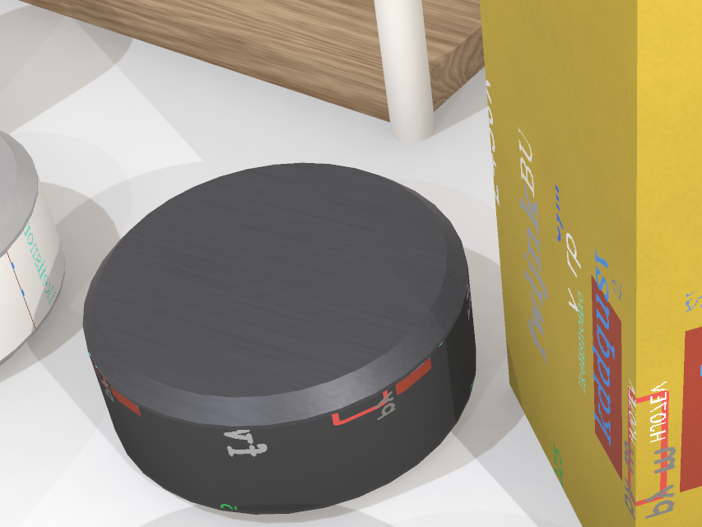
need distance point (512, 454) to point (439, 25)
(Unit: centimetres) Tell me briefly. I get 15.7 cm.
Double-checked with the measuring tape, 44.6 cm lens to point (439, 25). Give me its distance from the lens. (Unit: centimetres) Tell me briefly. 44.6 cm.
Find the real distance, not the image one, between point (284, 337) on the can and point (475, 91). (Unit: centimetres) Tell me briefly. 15.8 cm
